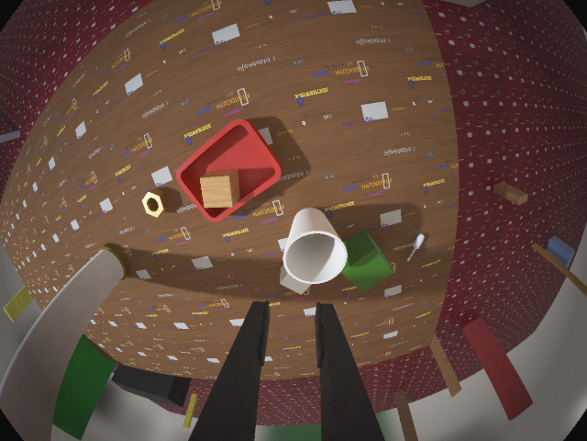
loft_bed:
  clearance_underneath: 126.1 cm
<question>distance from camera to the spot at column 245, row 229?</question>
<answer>33.2 cm</answer>
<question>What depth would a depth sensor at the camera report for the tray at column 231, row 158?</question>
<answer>28.4 cm</answer>
